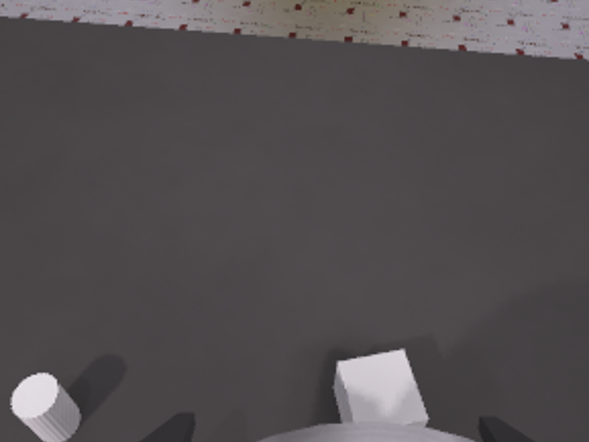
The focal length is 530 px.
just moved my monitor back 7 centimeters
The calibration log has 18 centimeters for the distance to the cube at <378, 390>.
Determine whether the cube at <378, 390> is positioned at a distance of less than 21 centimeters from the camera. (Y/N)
Y
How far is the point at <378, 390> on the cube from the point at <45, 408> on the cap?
10.6 centimeters
